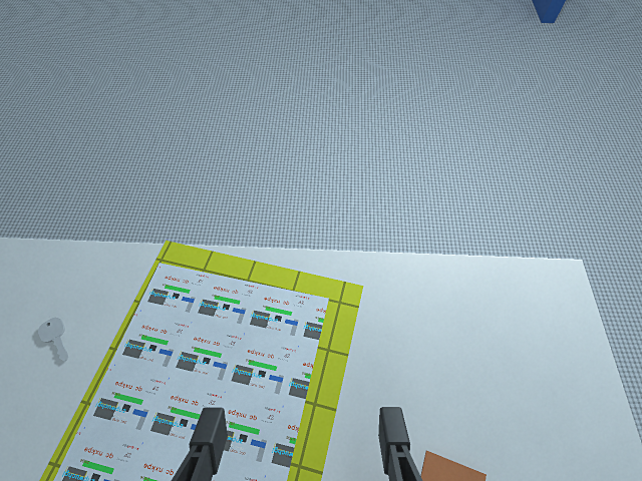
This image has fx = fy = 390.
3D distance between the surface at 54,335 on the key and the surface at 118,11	205.4 centimeters.
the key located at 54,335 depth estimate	42.4 centimeters.
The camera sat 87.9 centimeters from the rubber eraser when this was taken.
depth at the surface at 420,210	130.4 centimeters.
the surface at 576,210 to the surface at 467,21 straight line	110.1 centimeters.
